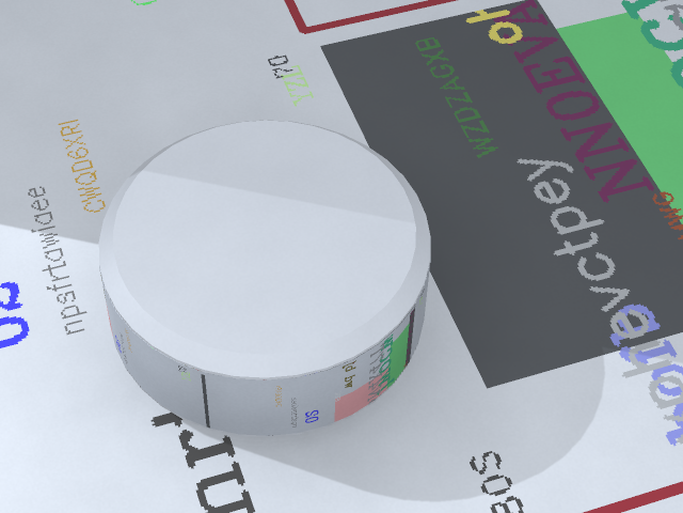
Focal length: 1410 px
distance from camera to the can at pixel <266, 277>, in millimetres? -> around 348 mm
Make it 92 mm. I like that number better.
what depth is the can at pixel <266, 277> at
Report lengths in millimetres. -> around 348 mm
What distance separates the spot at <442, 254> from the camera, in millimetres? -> around 398 mm
